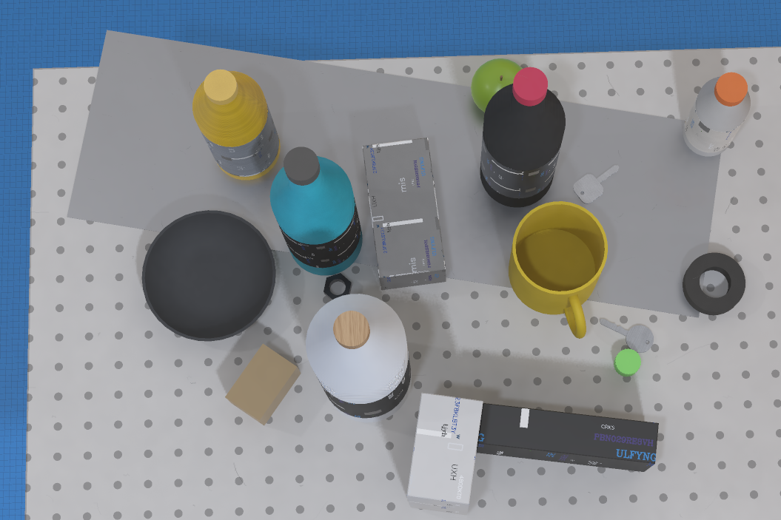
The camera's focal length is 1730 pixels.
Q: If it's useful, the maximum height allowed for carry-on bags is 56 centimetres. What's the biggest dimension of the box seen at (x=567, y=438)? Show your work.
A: Depth ≈ 163.5 cm
Edges: (480, 427), (656, 448)
Size in the image = √((656 − 480)² + (448 − 427)²) = 177 px
Physical size = depth × size in the image / focal length = 163.5 × 177 / 1730 = 16.7 cm
